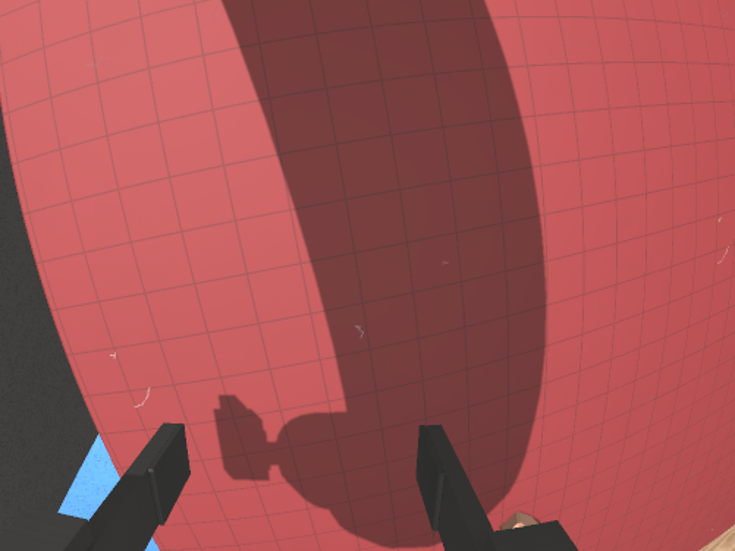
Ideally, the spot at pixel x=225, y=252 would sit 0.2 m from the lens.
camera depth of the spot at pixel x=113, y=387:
0.174 m
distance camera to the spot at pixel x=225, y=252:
0.167 m
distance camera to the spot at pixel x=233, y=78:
0.15 m
